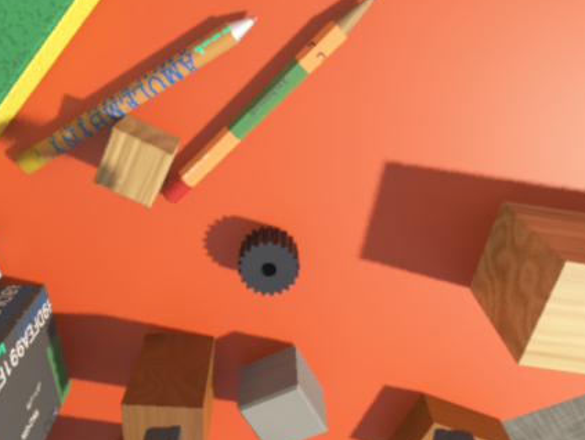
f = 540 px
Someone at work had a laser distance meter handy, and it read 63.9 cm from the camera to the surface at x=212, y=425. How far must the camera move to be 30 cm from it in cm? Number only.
33.9

